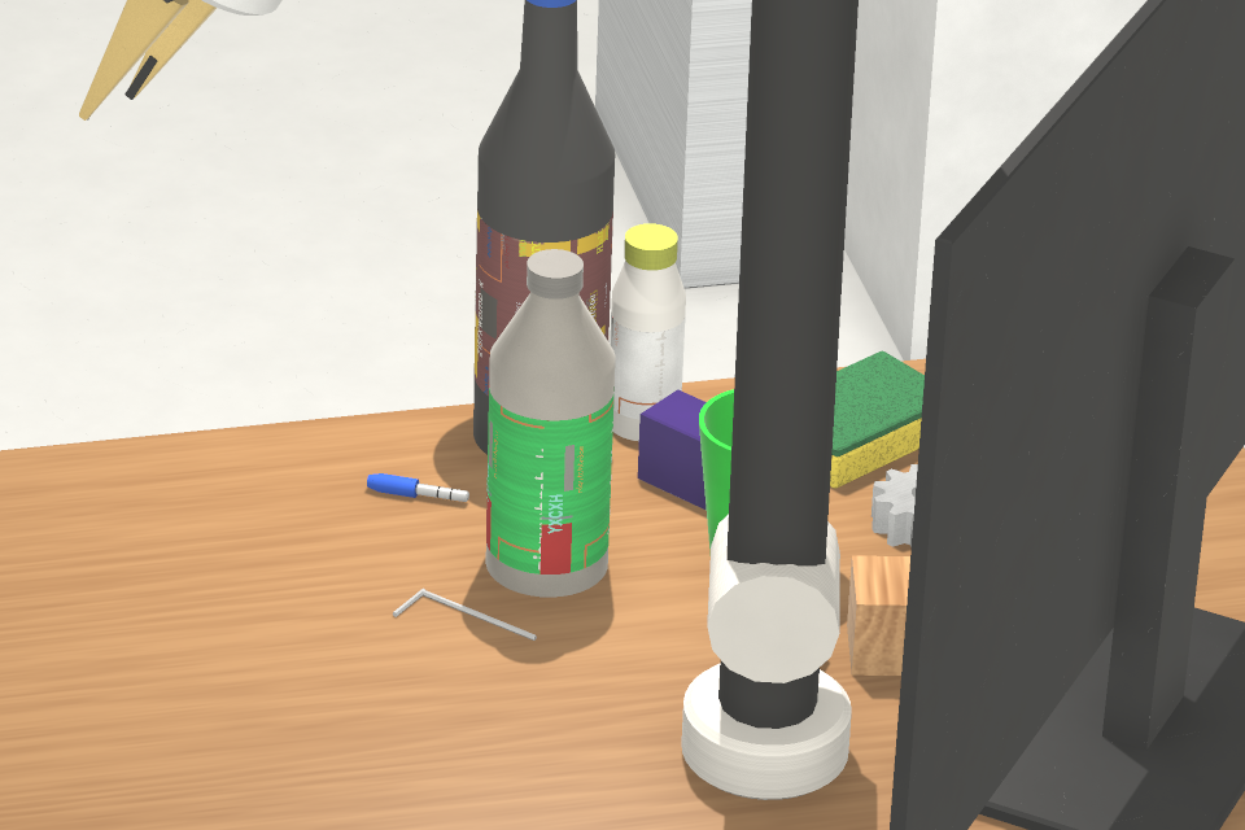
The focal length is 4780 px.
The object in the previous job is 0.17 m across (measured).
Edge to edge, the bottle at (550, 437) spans 0.07 m.
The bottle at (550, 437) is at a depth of 2.56 m.
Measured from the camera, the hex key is 2.6 m away.
